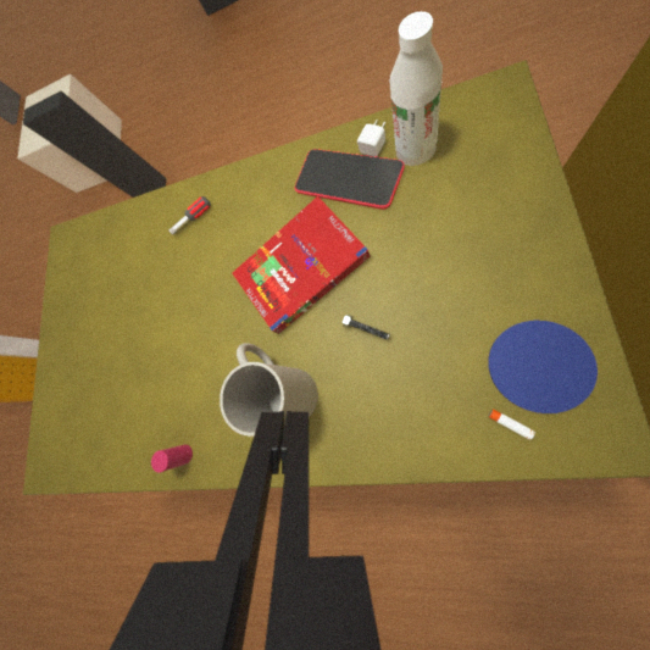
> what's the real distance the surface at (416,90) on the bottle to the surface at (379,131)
About 4.3 inches.
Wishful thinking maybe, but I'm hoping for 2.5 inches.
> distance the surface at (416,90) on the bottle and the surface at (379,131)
Somewhere around 4.3 inches.
